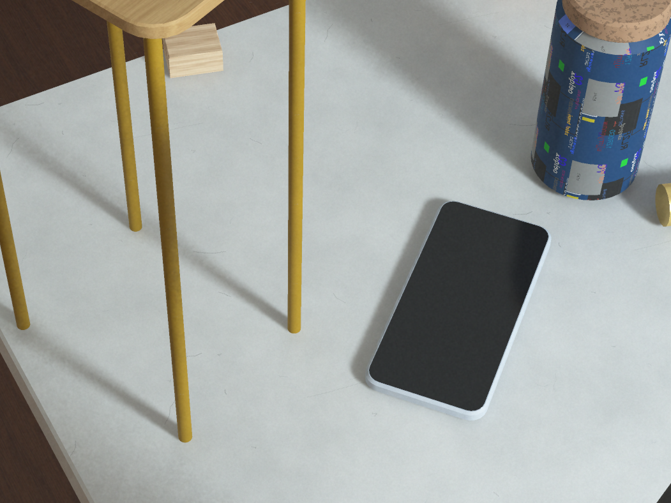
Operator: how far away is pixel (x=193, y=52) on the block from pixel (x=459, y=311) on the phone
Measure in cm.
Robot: 26.3cm
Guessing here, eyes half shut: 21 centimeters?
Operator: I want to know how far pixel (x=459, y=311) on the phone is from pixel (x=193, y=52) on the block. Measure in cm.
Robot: 26.3cm
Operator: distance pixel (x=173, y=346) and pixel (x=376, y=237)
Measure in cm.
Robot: 20.6cm
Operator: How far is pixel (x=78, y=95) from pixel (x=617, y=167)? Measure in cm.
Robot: 35.3cm
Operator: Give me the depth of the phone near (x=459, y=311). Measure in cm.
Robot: 95.4cm
